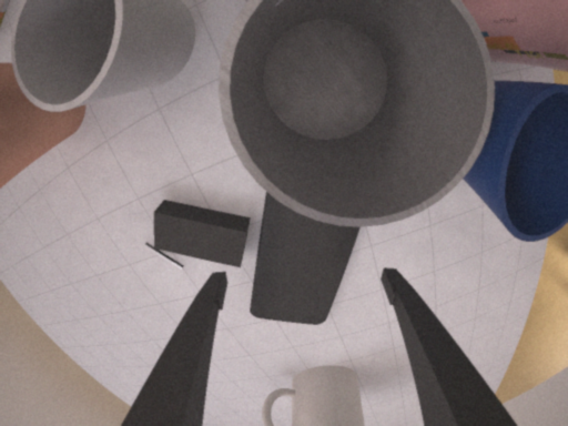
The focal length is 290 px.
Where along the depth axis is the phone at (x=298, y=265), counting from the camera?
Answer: Seen from the camera, the phone at (x=298, y=265) lies at a depth of 21.9 cm.
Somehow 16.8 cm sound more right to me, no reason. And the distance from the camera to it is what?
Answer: The distance from the camera to the phone at (x=298, y=265) is 21.9 cm.
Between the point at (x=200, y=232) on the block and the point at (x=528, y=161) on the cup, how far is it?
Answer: The point at (x=528, y=161) on the cup and the point at (x=200, y=232) on the block are 20.8 cm apart.
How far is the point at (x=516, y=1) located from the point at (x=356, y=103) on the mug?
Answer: Between the point at (x=356, y=103) on the mug and the point at (x=516, y=1), the distance is 11.2 cm.
